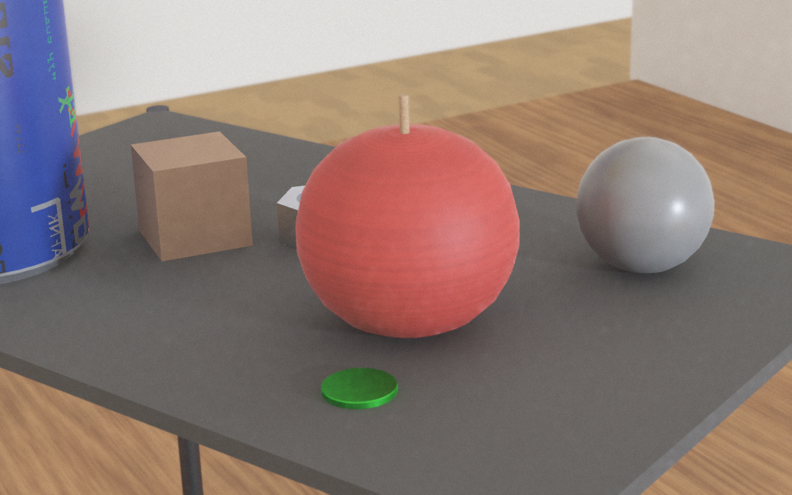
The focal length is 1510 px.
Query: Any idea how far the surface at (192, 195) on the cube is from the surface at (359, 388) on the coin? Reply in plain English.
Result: Approximately 11.2 cm.
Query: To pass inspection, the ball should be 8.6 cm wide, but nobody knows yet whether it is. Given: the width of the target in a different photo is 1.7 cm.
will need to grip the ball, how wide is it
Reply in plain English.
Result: The ball: about 3.9 cm.
